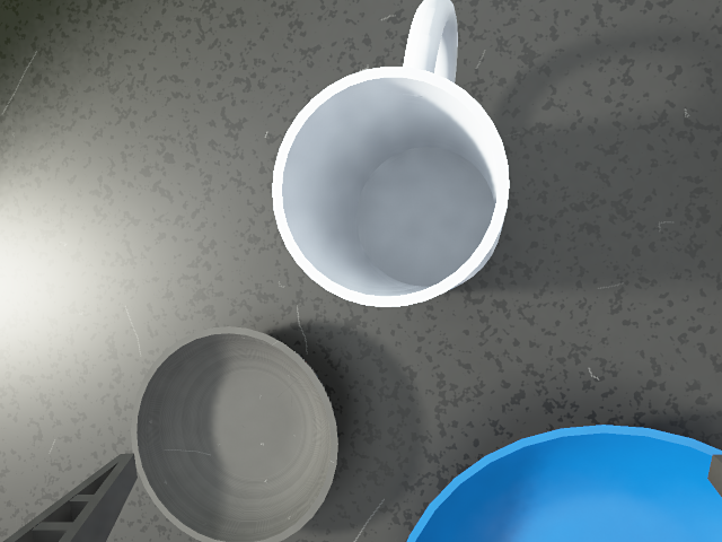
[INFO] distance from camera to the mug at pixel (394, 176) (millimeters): 263
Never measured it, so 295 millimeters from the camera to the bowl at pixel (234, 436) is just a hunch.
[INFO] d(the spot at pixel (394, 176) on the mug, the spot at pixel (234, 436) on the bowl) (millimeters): 143
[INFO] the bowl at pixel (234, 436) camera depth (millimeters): 280
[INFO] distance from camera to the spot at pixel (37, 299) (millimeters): 308
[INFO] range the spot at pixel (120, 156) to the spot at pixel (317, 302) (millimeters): 127
